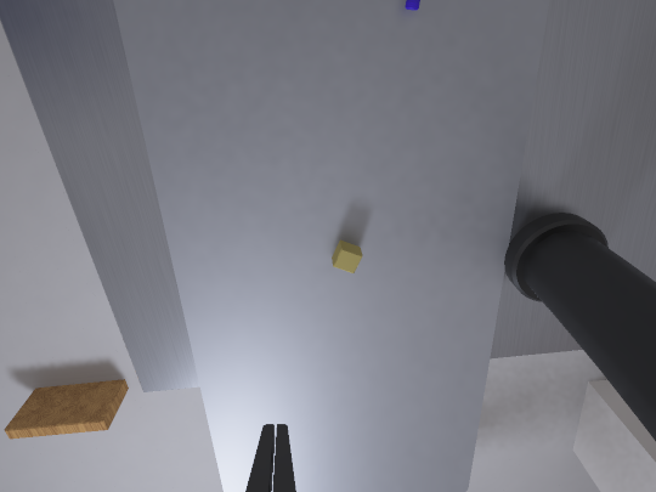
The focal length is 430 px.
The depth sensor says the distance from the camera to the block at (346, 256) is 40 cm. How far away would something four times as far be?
That would be 160 cm.
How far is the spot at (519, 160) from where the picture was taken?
The z-distance from the camera to the spot at (519, 160) is 39.1 cm.
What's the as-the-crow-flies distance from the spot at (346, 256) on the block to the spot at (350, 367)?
Measured point to point, the spot at (346, 256) on the block and the spot at (350, 367) are 15.3 cm apart.
